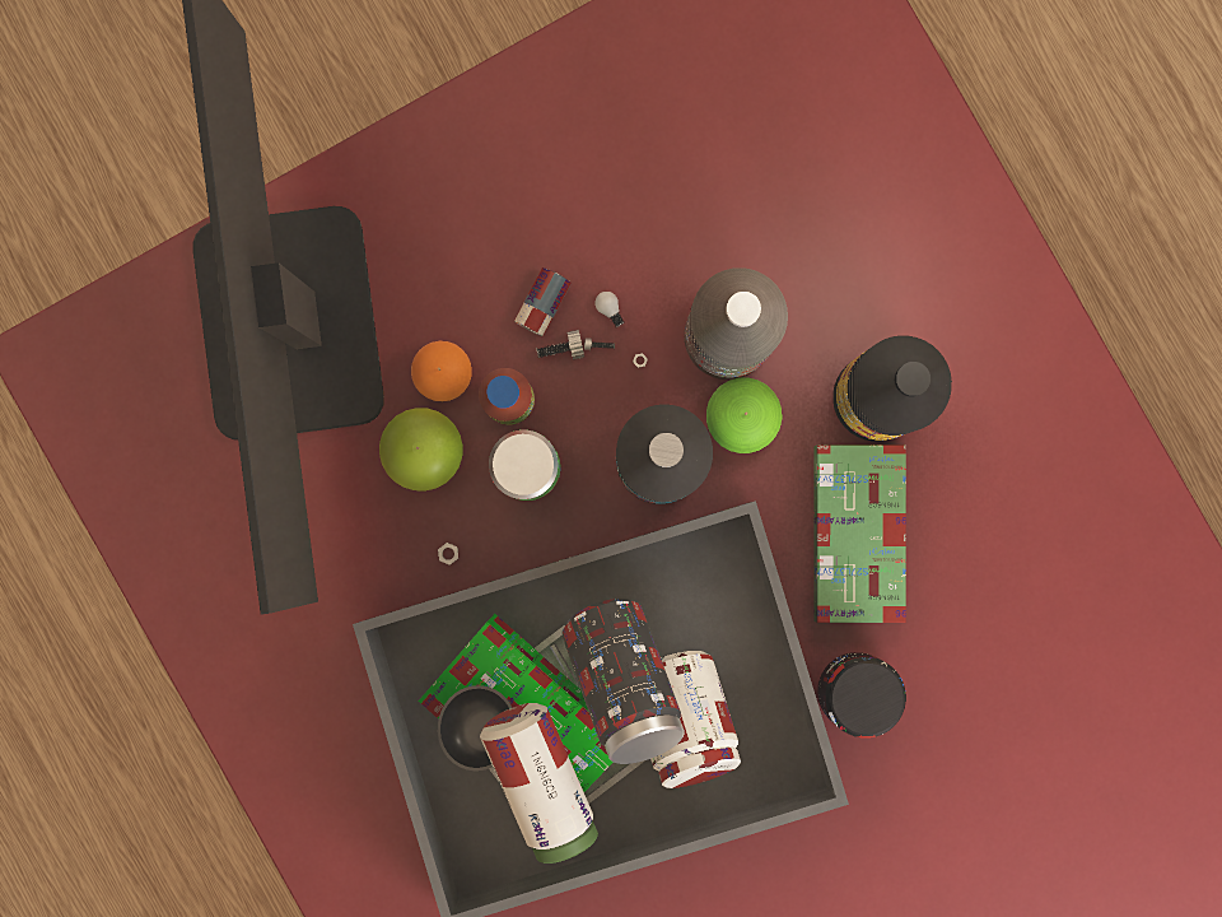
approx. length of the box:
0.17m
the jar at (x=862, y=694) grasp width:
0.09m
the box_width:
0.09m
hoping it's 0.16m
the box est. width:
0.09m
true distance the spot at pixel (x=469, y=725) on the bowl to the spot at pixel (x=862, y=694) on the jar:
0.38m
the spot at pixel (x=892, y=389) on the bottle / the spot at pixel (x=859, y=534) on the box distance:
0.28m
